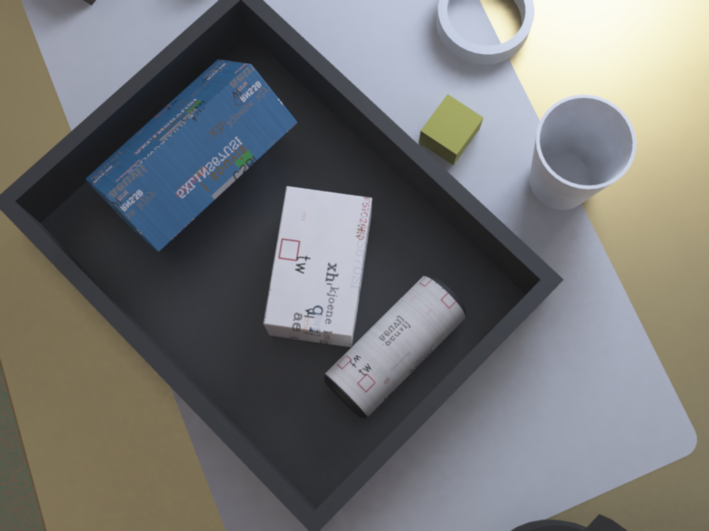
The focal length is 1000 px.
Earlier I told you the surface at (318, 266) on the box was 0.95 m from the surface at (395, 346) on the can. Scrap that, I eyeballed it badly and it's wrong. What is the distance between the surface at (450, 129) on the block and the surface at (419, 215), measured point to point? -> Approximately 0.09 m.
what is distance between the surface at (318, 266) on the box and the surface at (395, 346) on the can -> Approximately 0.1 m.
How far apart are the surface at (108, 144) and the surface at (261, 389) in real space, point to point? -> Approximately 0.27 m.
